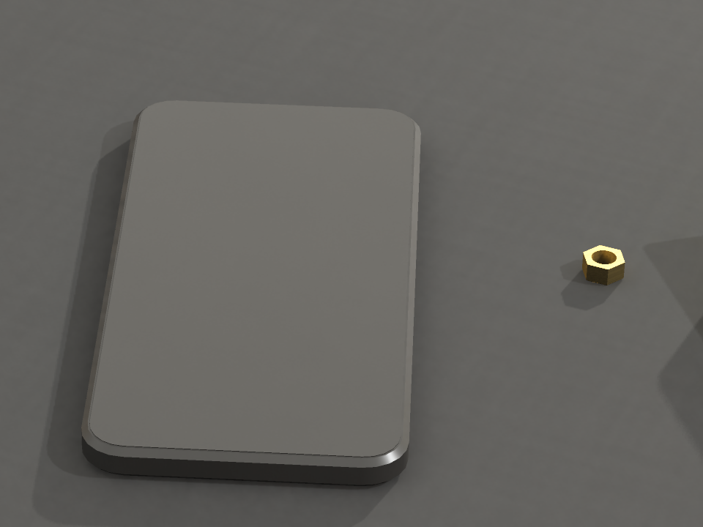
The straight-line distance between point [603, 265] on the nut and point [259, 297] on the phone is 9 cm.
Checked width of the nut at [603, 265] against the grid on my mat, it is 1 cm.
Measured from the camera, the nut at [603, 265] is 83 cm away.
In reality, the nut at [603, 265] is 1 cm wide.
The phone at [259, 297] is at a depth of 81 cm.
